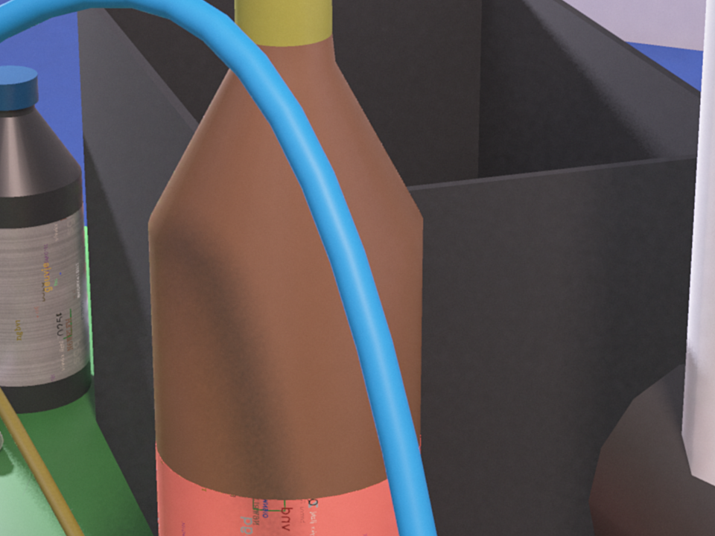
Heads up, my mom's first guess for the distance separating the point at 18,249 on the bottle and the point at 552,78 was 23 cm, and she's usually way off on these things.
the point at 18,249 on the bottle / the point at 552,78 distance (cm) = 27
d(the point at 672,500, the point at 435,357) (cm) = 13.9
